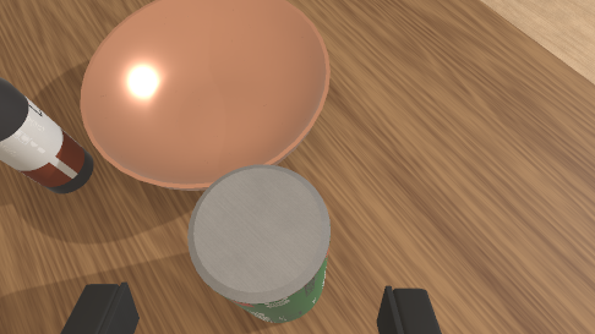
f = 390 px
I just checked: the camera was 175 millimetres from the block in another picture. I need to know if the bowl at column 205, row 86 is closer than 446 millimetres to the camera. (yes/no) yes
